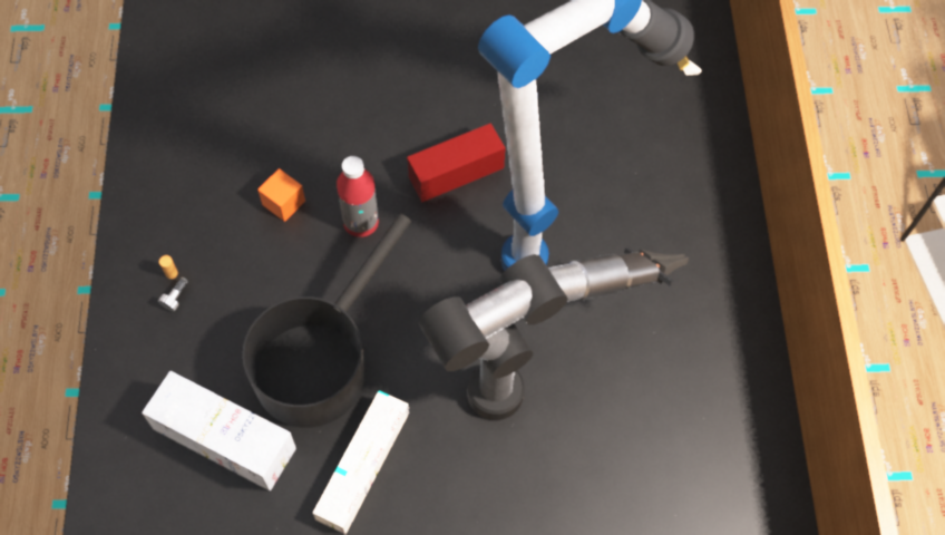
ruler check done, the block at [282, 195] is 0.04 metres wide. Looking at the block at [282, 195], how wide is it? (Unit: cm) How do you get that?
True size ~ 4.0 cm (as stated)
No estimate is needed, so the answer is 4.0 cm.
